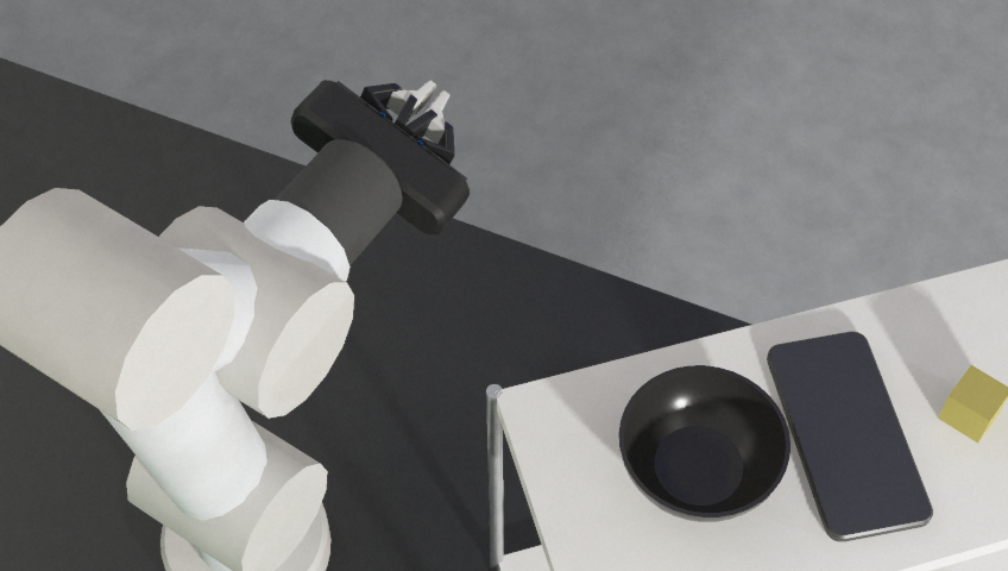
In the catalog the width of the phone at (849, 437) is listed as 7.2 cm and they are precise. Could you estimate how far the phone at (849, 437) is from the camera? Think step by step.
True size = 7.2 cm (from the question)
Edges: (799, 453), (898, 418)
Apparent size = sqrt((898 - 799)^2 + (453 - 418)^2) = 105 px
Focal length ≈ 1560 px
Distance from the camera = focal length * true size / apparent size = 1560 * 7.2 / 105 = 107.0 cm
